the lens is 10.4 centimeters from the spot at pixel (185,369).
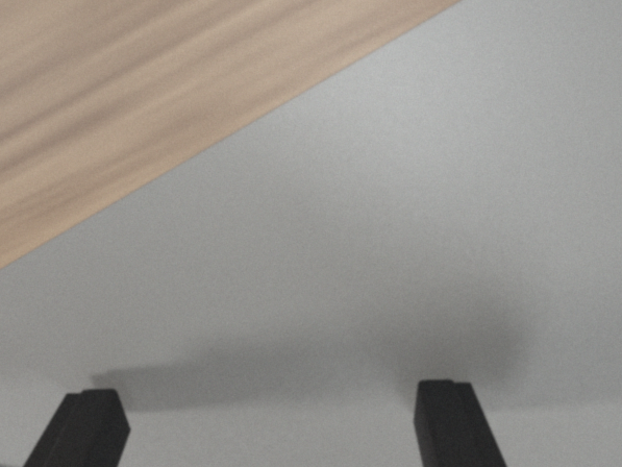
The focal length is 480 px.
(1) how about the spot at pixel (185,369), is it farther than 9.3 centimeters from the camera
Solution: Yes
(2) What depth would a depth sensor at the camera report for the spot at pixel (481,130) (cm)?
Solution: 7.2 centimeters
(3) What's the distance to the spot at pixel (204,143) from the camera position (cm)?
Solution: 7.5 centimeters
